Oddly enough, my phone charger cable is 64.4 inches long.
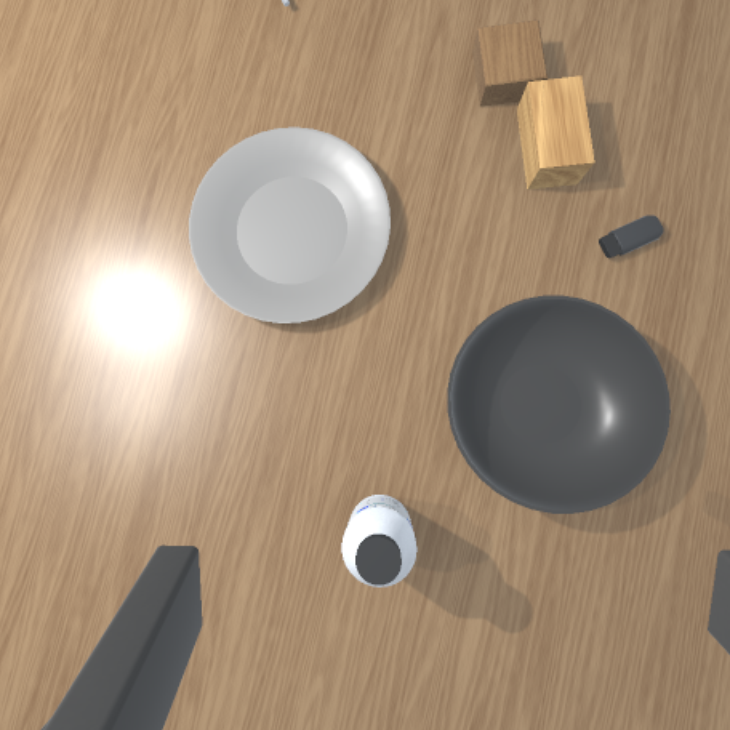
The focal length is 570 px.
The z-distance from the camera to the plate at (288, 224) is 21.1 inches.
